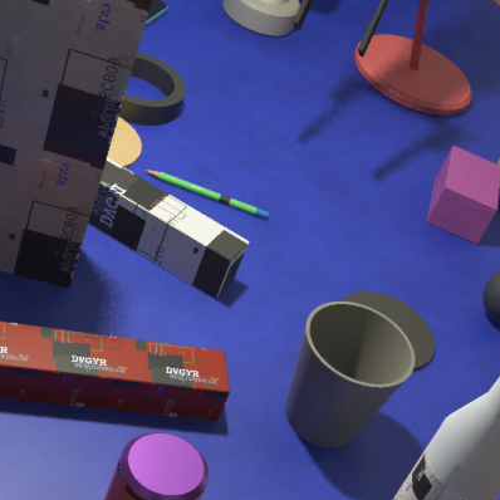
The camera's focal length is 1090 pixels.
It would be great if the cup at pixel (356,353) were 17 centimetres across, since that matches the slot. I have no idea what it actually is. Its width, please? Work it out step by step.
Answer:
Depth ≈ 83.9 cm
Opposite edges: (295, 363), (396, 389)
Apparent size = √((396 - 295)² + (389 - 363)²) = 104 px
Actual size = depth × apparent size / focal length = 83.9 × 104 / 1090 = 8.0 cm
